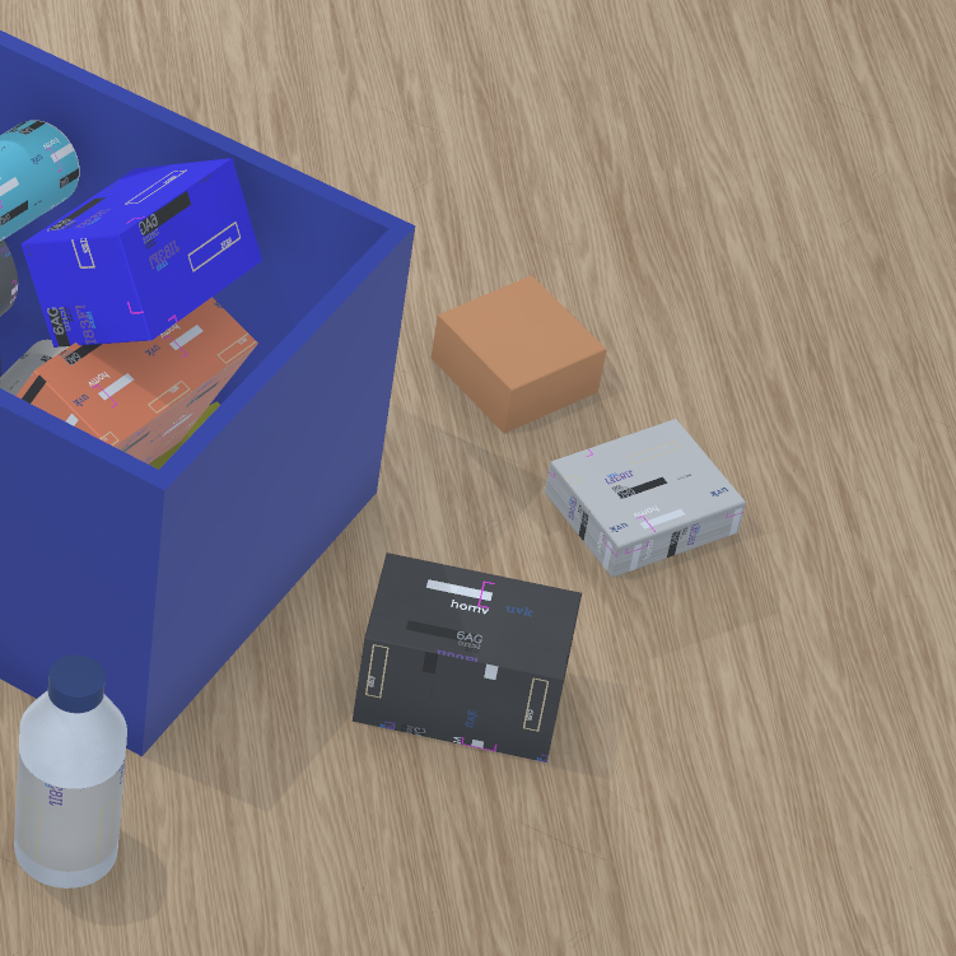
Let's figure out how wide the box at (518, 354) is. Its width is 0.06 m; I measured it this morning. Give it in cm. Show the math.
True size: about 6.0 cm (as stated)
There's nothing to calculate: the width is 6.0 cm.
